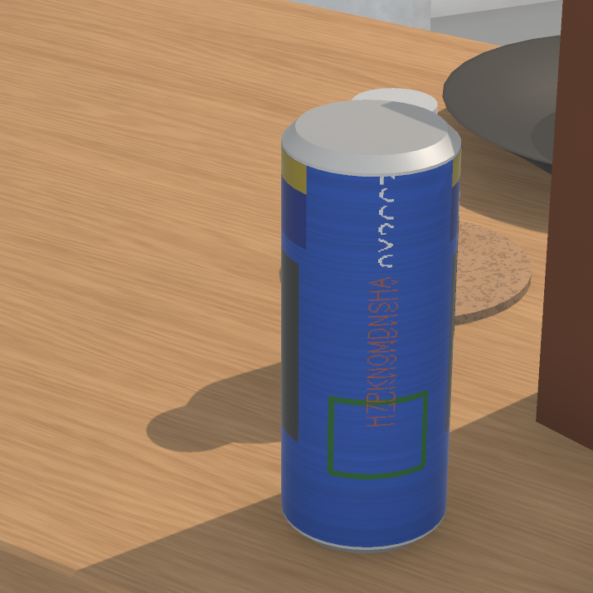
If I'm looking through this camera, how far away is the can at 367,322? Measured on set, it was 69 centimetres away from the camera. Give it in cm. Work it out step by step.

Depth ≈ 69.0 cm (your figure)
Answer: 69.0 cm
